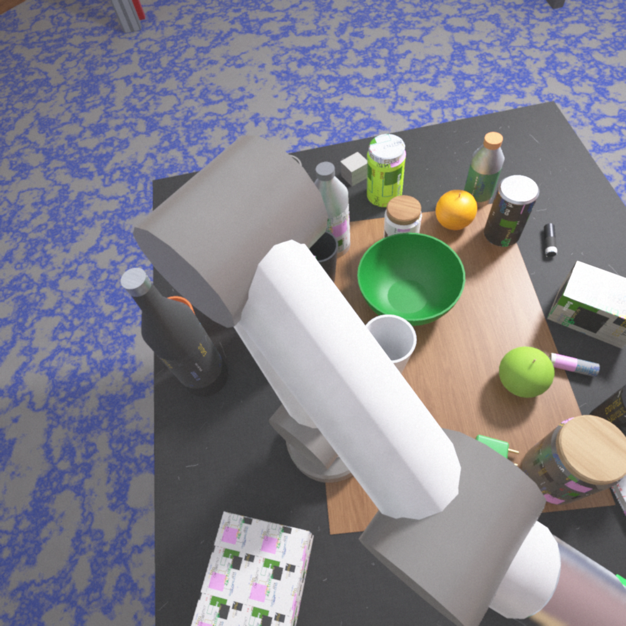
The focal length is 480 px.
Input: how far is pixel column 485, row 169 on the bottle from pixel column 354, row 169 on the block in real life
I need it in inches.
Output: About 10.1 in.
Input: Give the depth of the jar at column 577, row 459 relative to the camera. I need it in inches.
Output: About 21.9 in.
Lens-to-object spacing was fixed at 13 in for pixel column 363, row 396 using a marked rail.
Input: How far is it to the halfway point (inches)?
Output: 6.5 in.
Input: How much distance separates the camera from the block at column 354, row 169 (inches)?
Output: About 38.4 in.
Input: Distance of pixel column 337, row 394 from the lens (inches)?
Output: About 13 in.
